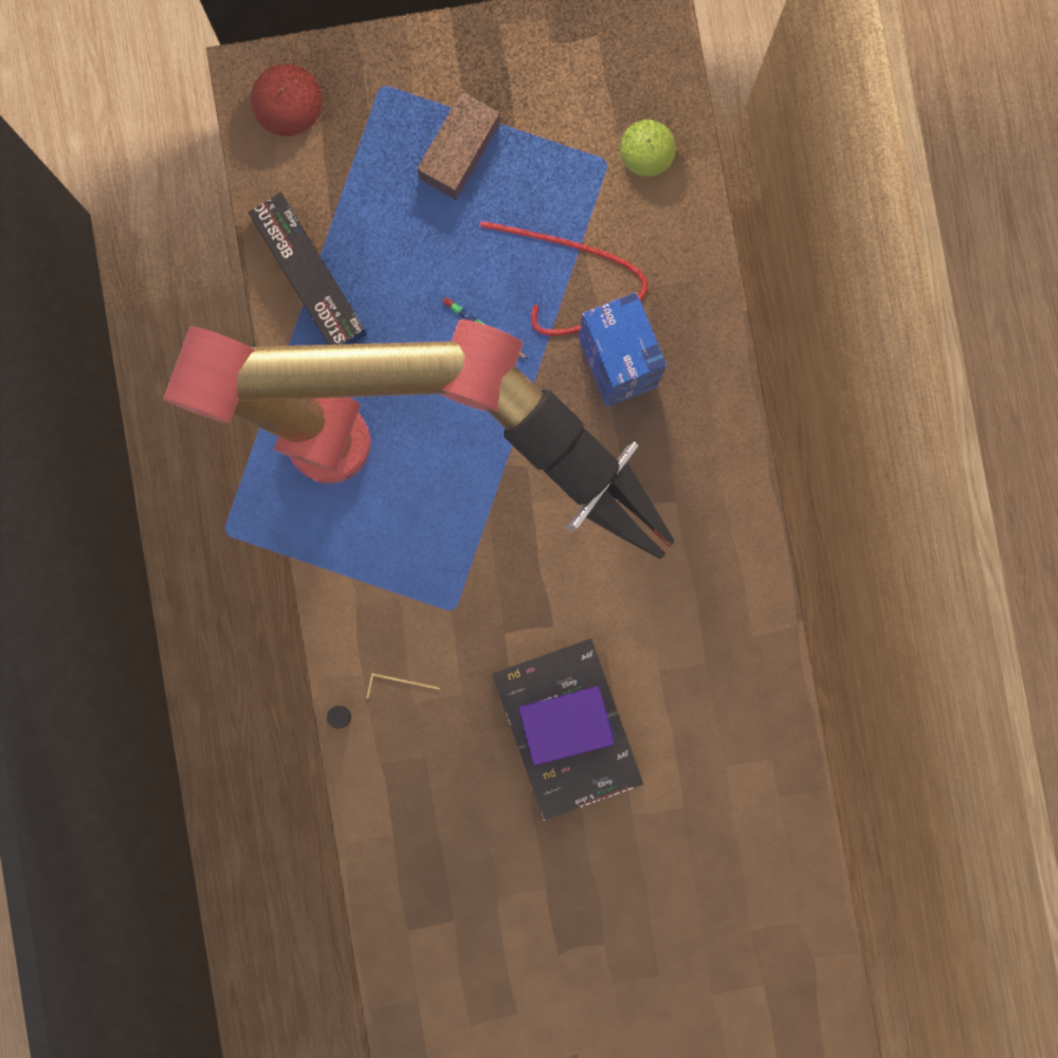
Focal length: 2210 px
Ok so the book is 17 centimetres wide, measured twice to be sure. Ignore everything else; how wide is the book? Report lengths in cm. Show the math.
True size = 17.0 cm (your figure)
So the width is 17.0 cm.
